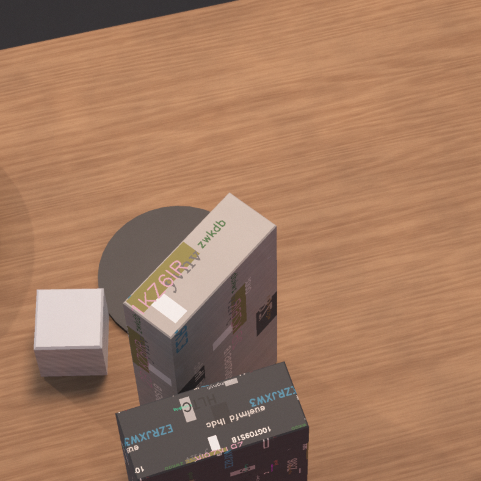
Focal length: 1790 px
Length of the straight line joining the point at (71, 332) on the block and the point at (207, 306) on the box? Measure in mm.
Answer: I'd say 157 mm.
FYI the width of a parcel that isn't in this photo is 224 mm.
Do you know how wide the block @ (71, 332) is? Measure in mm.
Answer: I'd estimate 43 mm.
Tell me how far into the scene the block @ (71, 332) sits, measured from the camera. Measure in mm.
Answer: I'd say 1066 mm.
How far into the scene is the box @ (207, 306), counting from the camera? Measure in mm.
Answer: 938 mm.
